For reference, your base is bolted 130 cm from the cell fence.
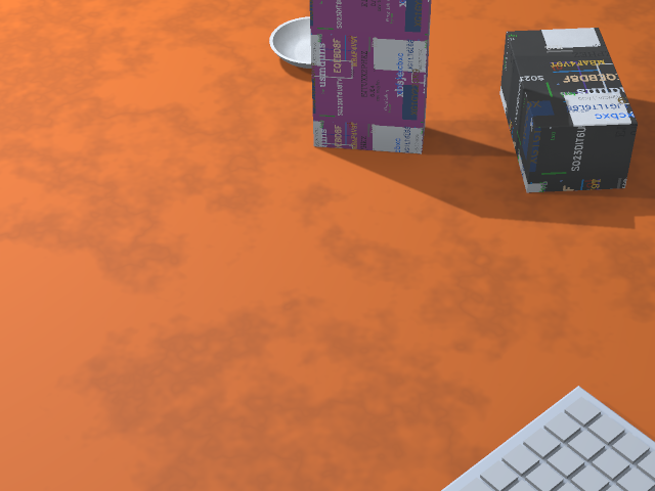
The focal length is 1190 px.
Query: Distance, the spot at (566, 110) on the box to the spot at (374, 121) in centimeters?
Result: From the spot at (566, 110) on the box to the spot at (374, 121) it is 15.3 cm.
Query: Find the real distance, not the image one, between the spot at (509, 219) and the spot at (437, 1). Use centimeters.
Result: The direct distance between the spot at (509, 219) and the spot at (437, 1) works out to 32.1 cm.
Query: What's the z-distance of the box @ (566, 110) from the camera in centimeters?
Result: The camera sees the box @ (566, 110) at a depth of 90.3 cm.
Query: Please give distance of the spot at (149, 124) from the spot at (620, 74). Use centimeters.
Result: A straight line from the spot at (149, 124) to the spot at (620, 74) would be 41.4 cm long.
